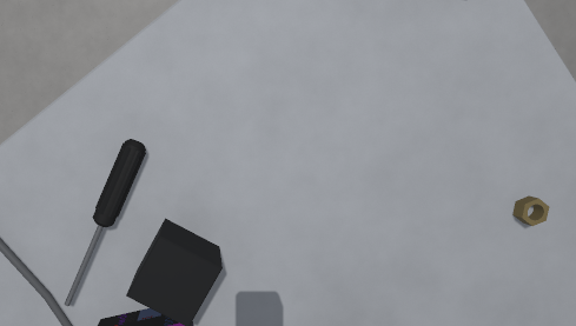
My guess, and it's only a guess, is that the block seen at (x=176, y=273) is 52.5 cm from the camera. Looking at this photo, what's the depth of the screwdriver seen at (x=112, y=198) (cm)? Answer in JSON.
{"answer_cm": 28.3}
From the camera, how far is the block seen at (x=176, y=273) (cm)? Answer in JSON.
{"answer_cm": 26.8}
